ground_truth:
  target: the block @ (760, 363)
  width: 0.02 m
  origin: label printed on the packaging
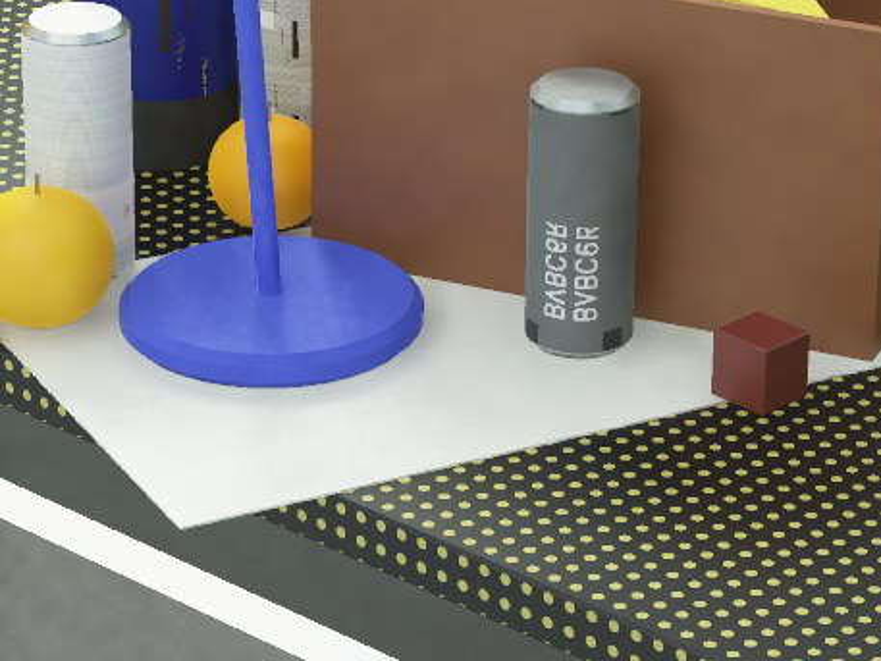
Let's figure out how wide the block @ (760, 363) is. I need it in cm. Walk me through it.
Real size ≈ 2.0 cm (as stated)
So the width is 2.0 cm.
